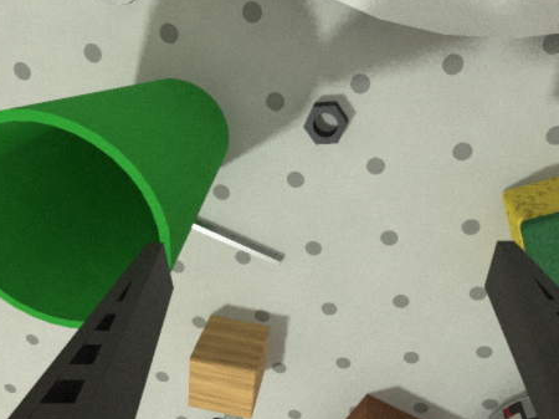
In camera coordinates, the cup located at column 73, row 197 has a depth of 18.2 cm.
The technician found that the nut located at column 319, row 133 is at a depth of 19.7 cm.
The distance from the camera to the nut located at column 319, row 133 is 19.7 cm.
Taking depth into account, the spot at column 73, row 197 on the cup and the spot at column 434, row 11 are 14.6 cm apart.
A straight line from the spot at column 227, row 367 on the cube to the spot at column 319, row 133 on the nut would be 11.9 cm long.
